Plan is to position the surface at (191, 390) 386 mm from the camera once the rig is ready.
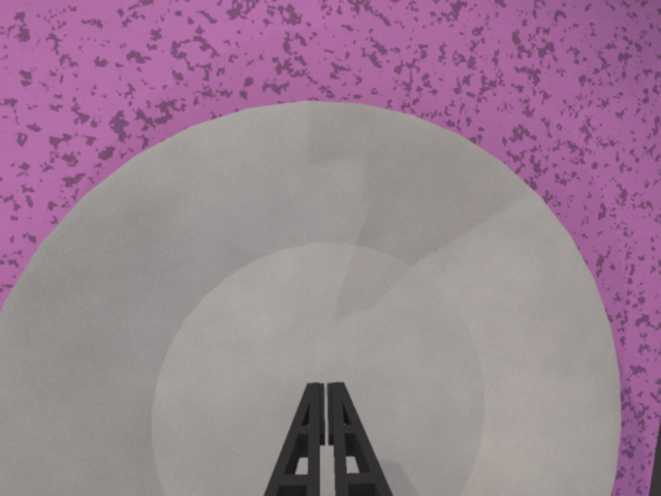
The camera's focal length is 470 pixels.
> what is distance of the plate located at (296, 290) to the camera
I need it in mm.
153 mm
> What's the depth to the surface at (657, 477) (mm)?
317 mm
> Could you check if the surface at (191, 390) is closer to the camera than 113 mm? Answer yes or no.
no
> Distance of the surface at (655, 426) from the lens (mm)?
185 mm
